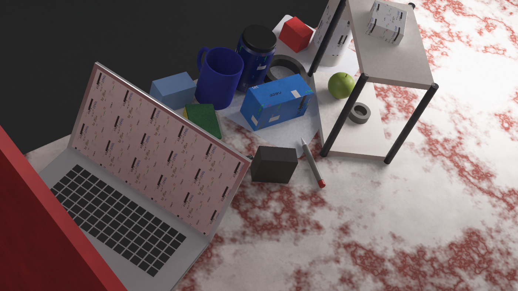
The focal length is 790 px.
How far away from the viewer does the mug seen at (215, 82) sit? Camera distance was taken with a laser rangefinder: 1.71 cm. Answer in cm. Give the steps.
1.71 cm can't be right, so I'll go by the picture.
Actual size ≈ 8.9 cm
Edges: (198, 77), (239, 79)
Size in pixels = √((239 - 198)² + (79 - 77)²) = 41 px
Distance = focal length × actual size / size in pixels = 790 × 8.9 / 41 = 171.5 cm
